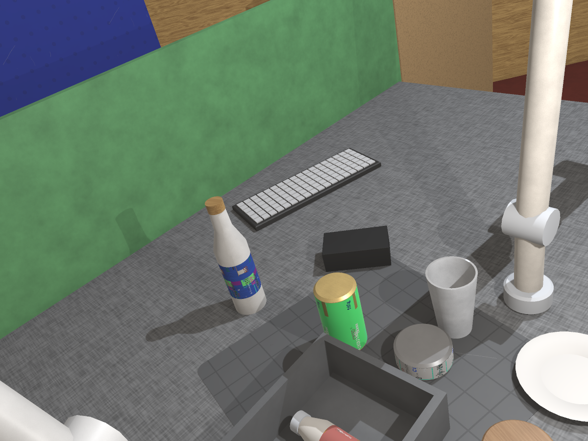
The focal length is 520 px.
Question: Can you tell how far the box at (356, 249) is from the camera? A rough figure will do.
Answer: Around 96 centimeters.

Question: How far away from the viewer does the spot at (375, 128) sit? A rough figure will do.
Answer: I'd estimate 146 centimeters.

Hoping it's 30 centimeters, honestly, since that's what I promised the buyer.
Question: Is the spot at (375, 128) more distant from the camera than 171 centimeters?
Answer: no

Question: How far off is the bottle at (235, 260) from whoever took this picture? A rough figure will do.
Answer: Depth: 88 centimeters.

